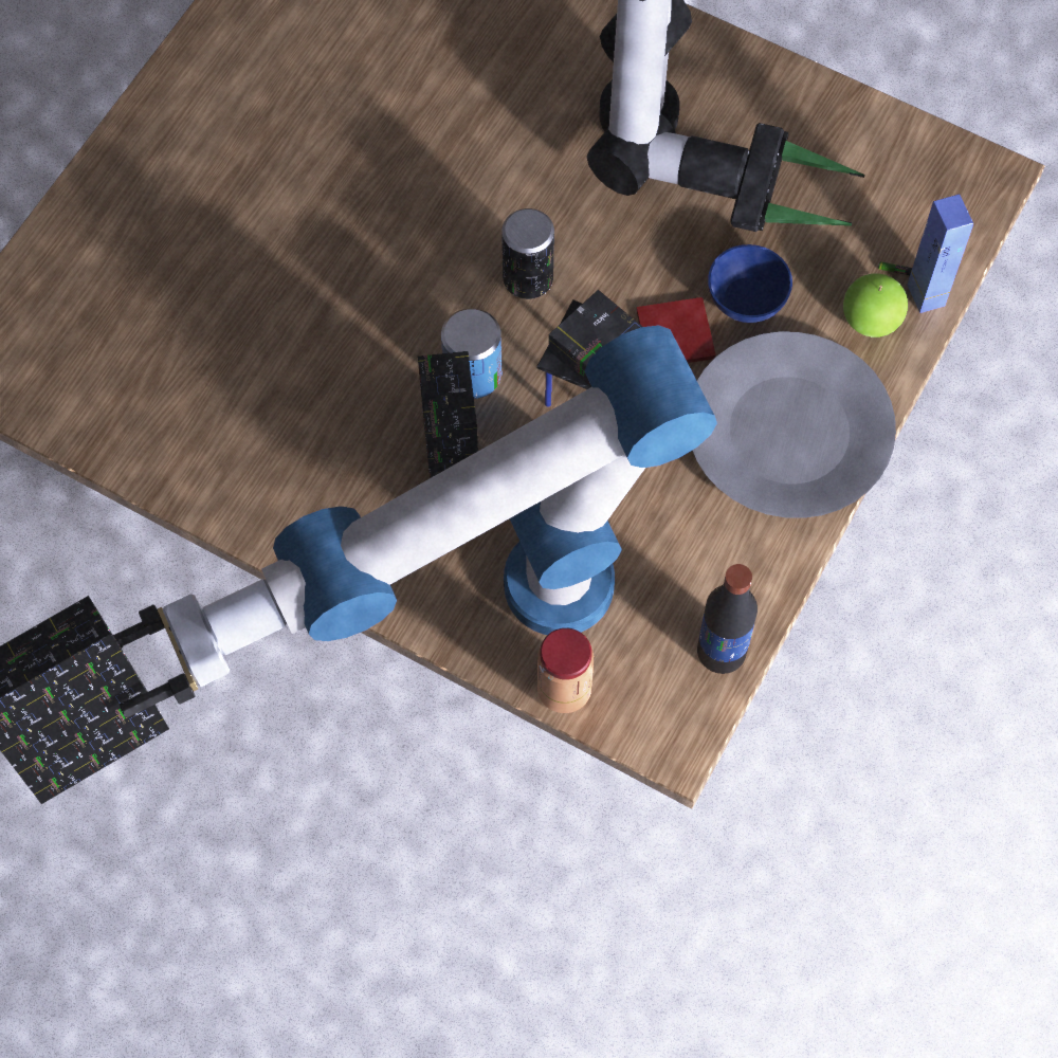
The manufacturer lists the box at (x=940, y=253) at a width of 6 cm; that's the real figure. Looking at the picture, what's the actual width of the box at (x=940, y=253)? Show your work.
True size = 6.0 cm (from the question)
No estimate is needed, so the answer is 6.0 cm.
